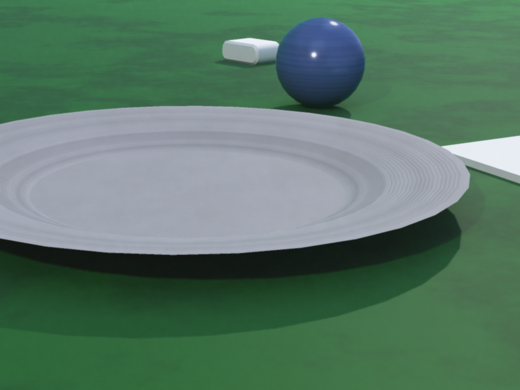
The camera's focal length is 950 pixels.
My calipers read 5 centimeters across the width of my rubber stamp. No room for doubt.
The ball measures 5 centimeters across.
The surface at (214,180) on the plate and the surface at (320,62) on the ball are 16 centimeters apart.
